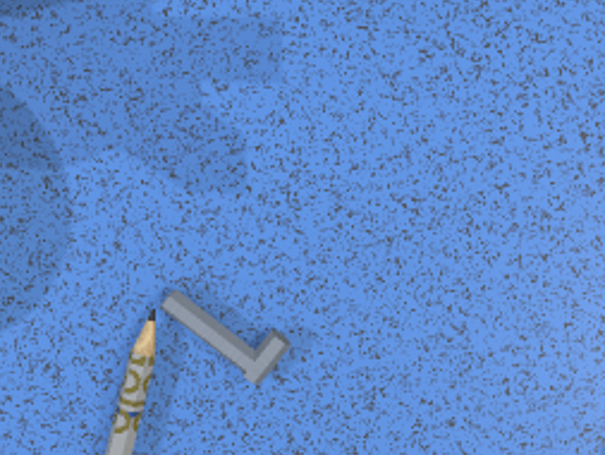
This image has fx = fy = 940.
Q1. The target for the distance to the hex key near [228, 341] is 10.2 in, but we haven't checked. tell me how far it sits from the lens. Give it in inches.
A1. 11.3 in

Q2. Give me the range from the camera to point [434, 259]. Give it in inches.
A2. 11.1 in

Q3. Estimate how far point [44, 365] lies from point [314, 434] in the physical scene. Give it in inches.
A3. 3.4 in

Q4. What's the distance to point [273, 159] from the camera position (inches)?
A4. 11.2 in

